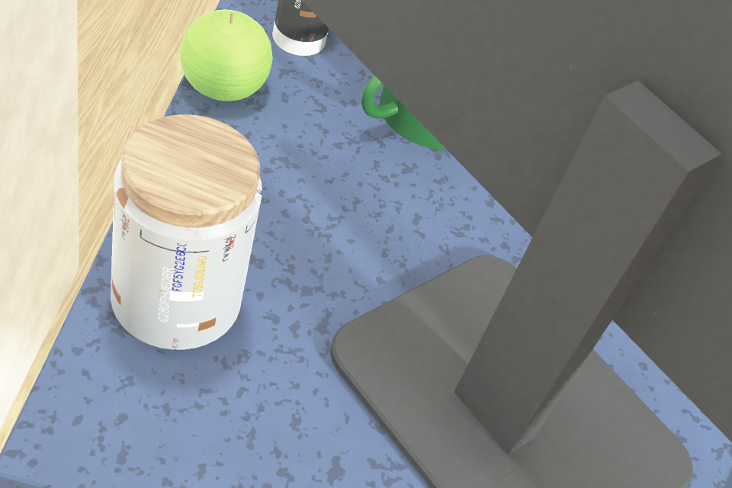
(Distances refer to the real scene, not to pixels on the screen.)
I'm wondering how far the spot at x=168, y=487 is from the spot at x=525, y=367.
22.5 cm

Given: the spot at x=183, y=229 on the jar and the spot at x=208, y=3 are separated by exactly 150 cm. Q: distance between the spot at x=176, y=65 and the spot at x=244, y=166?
133.3 cm

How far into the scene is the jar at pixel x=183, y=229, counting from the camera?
54.4 cm

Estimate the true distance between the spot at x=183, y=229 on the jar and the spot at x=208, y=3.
150 cm

